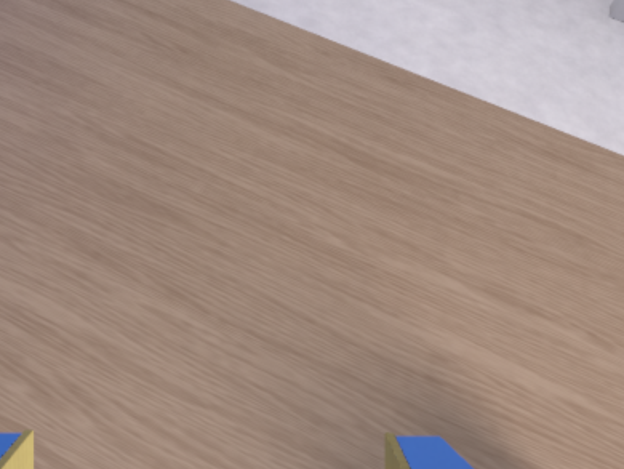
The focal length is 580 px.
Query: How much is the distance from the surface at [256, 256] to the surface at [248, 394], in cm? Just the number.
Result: 8.7
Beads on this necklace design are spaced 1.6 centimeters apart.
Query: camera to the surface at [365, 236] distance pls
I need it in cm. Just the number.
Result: 40.1
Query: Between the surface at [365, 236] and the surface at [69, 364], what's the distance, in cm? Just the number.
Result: 20.2
